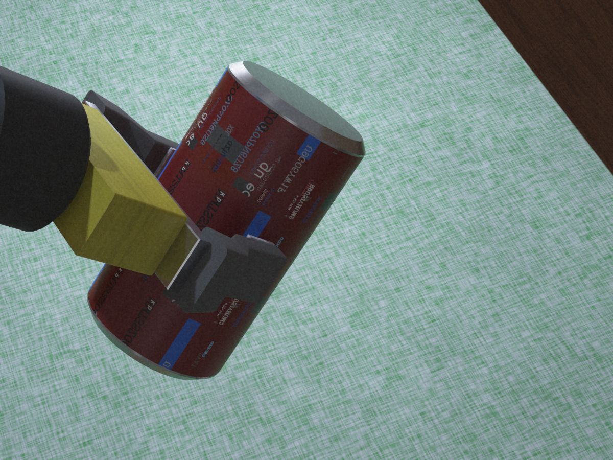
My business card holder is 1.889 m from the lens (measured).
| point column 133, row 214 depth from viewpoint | 0.378 m |
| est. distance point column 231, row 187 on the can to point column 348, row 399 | 0.391 m |
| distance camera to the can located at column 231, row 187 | 0.425 m |
